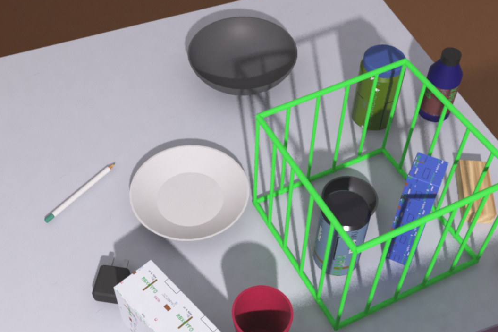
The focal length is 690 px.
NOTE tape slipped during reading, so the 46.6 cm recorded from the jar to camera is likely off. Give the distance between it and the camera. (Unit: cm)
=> 107.8
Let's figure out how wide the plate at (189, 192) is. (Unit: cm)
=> 18.3
